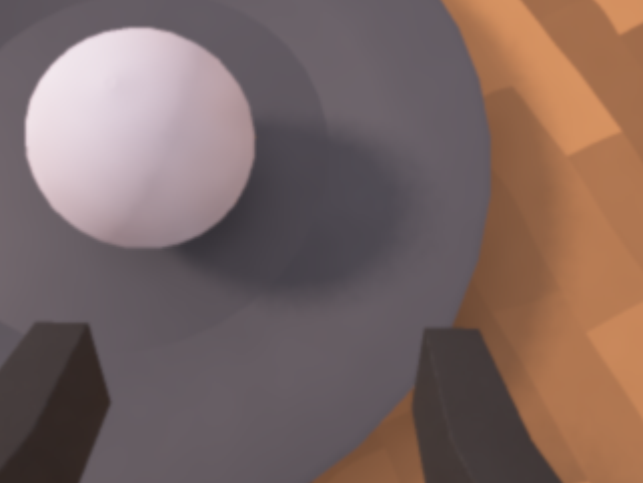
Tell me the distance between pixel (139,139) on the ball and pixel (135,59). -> Roughly 2.2 cm.
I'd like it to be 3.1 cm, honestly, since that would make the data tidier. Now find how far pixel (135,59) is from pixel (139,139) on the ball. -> Roughly 2.2 cm.
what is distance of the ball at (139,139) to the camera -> Roughly 13 cm.
